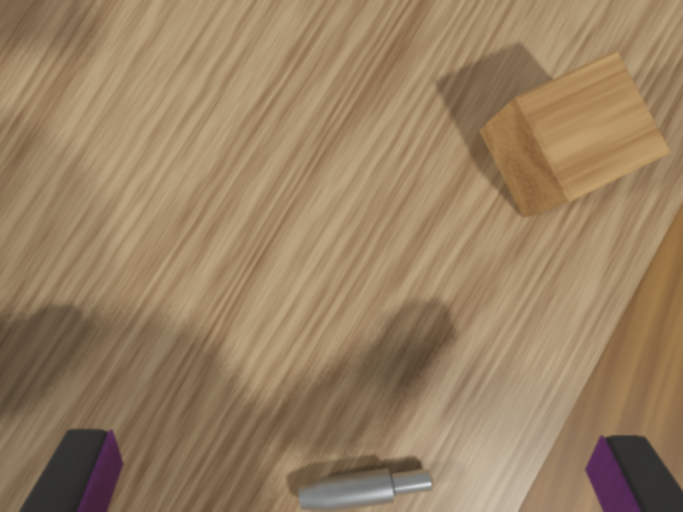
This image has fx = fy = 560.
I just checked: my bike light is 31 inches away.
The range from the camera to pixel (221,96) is 6 inches.
